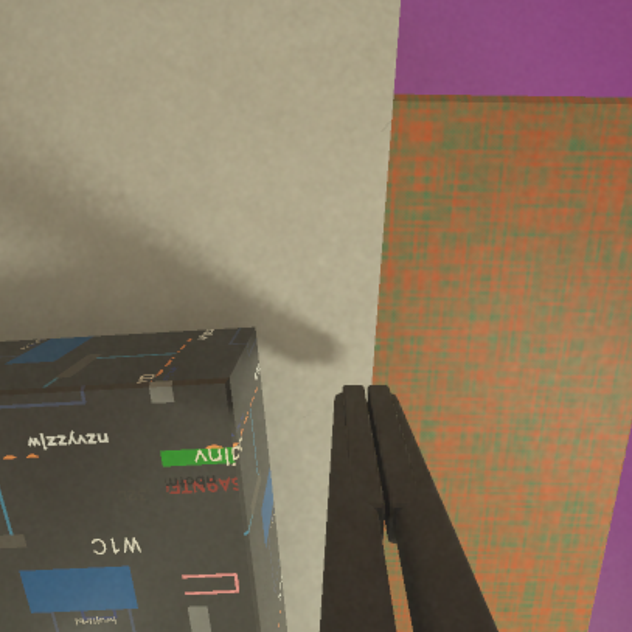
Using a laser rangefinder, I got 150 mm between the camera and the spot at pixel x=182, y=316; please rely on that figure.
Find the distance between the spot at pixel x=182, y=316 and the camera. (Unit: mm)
150
